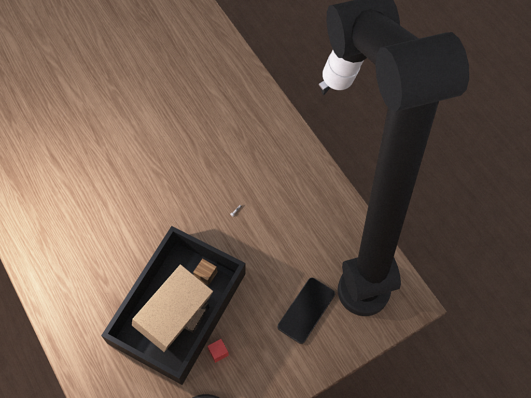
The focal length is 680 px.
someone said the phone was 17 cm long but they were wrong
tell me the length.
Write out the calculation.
Depth ≈ 160.1 cm
Edges: (289, 336), (323, 284)
Apparent span = √((323 - 289)² + (336 - 284)²) = 62 px
Real span = depth · apparent span / focal length = 160.1 · 62 / 680 = 14.6 cm
